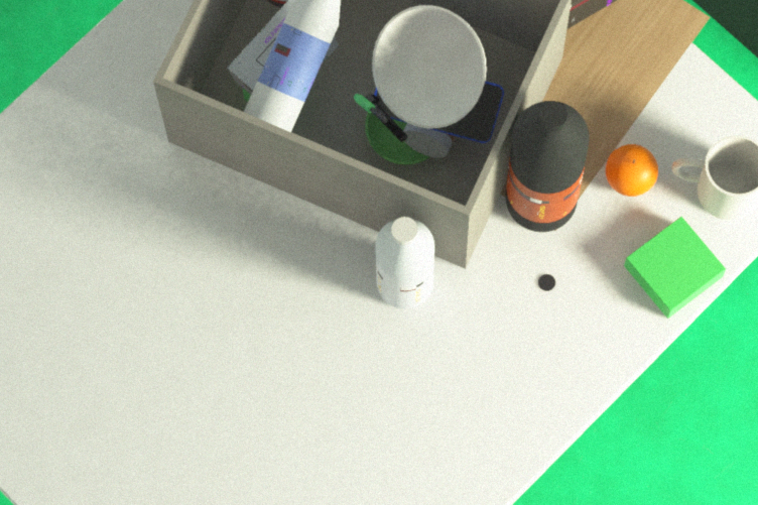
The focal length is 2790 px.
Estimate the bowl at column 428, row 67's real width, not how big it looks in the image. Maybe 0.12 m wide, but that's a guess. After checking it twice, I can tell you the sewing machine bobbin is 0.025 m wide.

0.14 m

